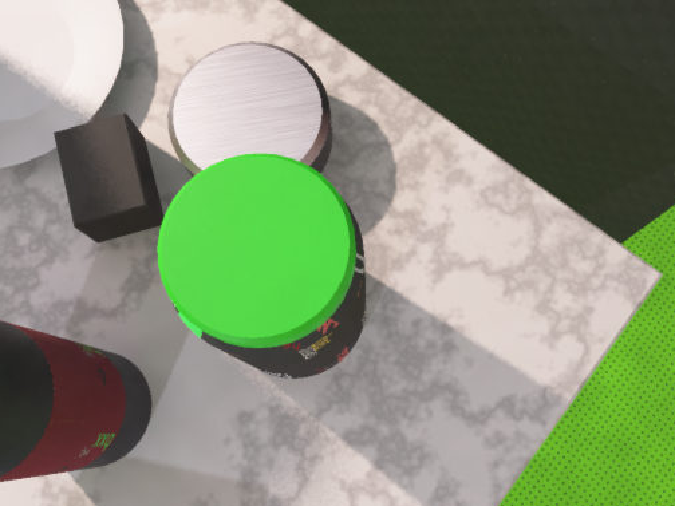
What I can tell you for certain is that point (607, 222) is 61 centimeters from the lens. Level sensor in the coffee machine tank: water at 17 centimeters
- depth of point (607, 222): 61 centimeters.
